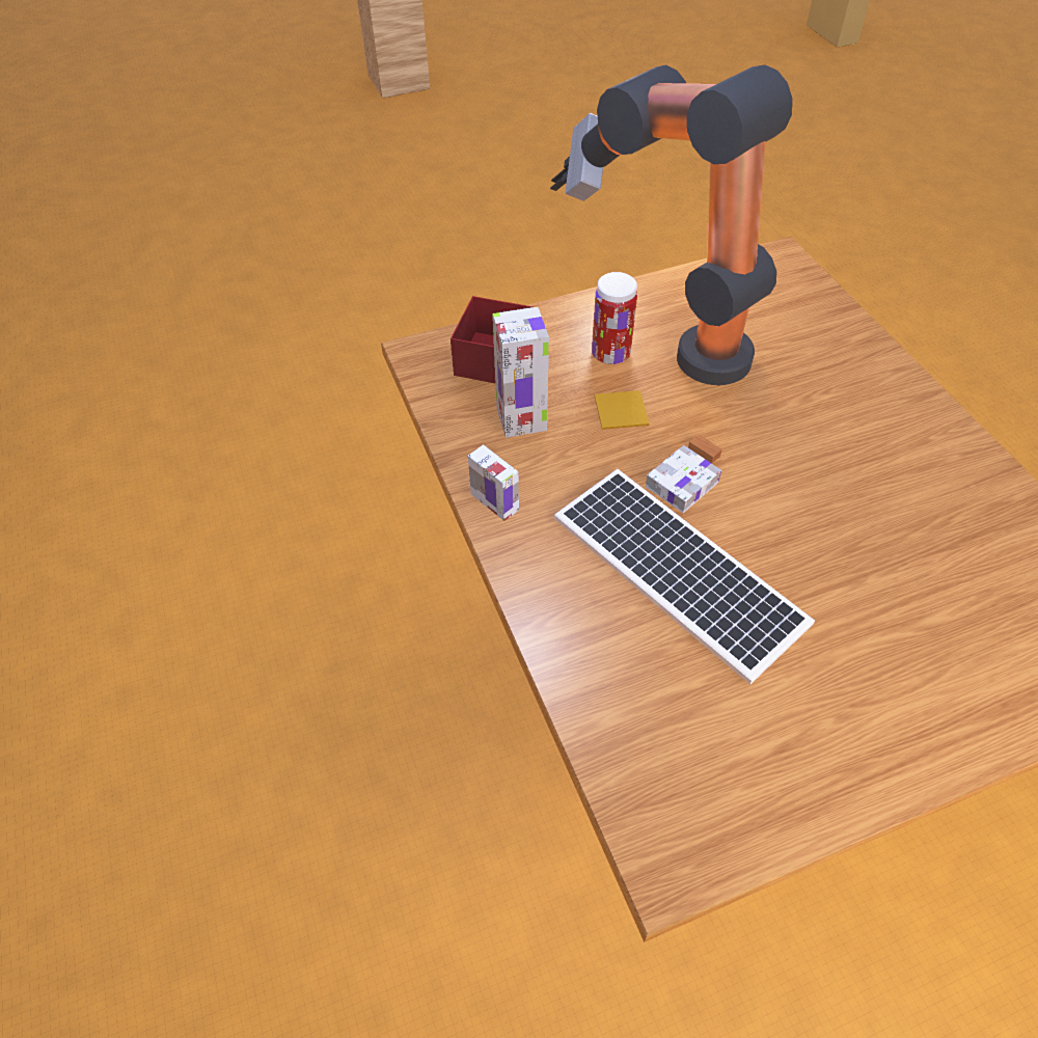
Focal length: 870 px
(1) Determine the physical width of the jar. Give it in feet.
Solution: around 0.2 ft
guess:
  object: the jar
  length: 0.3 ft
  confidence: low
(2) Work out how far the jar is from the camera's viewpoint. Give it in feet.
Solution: around 4.5 ft
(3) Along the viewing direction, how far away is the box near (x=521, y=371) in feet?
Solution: around 4.1 ft
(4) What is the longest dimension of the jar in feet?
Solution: around 0.5 ft
